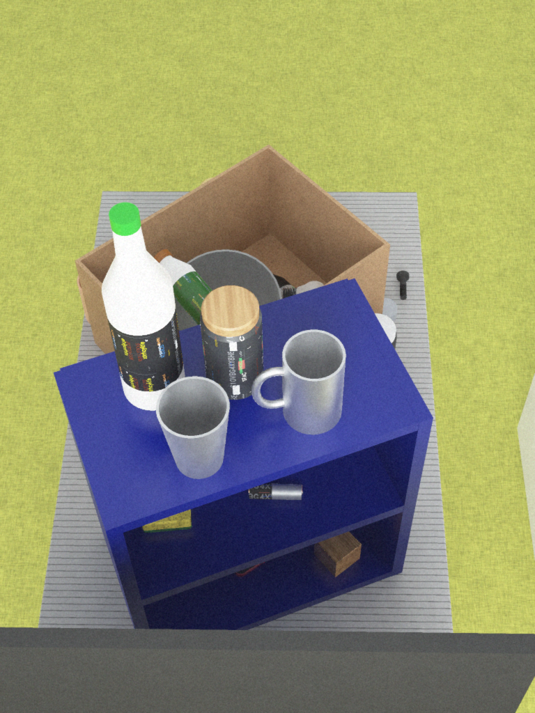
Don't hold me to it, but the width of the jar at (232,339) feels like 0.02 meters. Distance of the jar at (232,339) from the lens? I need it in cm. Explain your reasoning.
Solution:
Actual size ≈ 6.7 cm
Edge pixels: (203, 344), (262, 341)
Size in pixels = √((262 − 203)² + (344 − 341)²) = 59 px
Focal length ≈ 1090 px
Distance = focal length × actual size ÷ size in pixels = 1090 × 6.7 ÷ 59 = 123.8 cm
